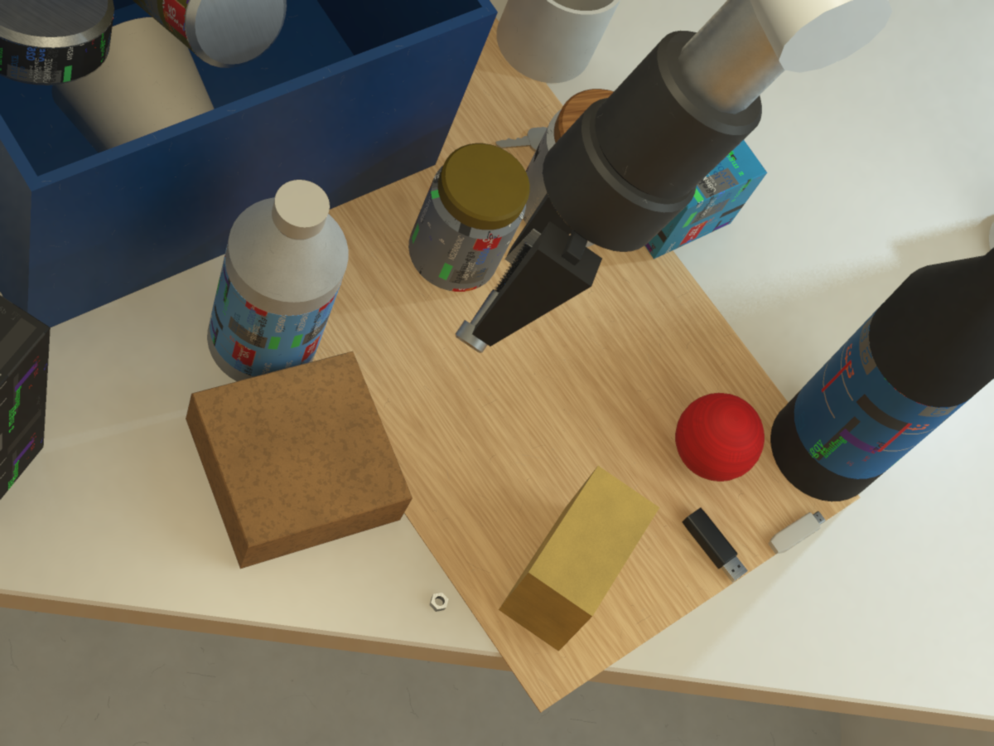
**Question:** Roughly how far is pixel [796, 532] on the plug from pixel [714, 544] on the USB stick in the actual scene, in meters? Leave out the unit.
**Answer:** 0.06

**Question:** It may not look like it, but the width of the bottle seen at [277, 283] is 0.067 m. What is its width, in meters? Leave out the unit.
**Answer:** 0.067

